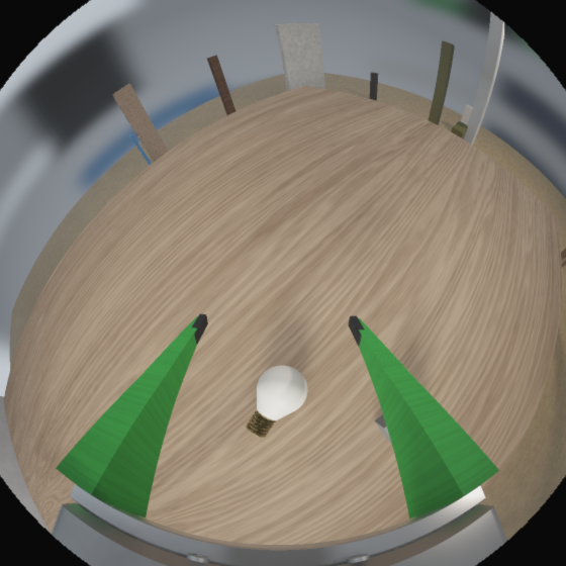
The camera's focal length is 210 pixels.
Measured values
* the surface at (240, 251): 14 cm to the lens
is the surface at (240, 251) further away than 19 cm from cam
no
